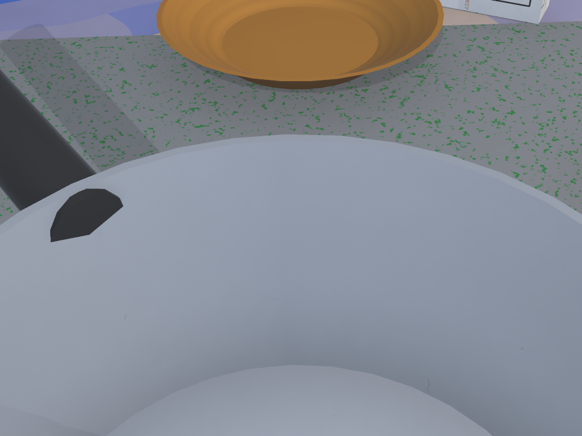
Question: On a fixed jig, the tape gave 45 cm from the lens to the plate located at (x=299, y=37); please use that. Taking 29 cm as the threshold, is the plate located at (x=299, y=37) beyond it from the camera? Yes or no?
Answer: yes

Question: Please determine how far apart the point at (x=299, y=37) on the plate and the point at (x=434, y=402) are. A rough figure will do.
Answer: 26 cm

